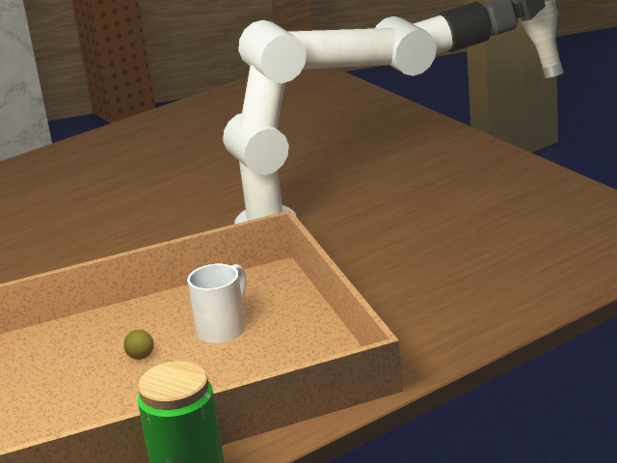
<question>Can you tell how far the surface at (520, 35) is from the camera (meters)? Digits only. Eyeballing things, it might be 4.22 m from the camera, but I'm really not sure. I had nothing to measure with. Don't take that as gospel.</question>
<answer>3.91</answer>
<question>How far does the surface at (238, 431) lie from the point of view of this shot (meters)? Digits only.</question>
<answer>1.69</answer>
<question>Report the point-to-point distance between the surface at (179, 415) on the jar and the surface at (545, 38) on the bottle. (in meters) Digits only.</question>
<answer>0.96</answer>
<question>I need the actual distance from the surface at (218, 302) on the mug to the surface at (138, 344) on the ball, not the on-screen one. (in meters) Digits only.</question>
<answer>0.12</answer>
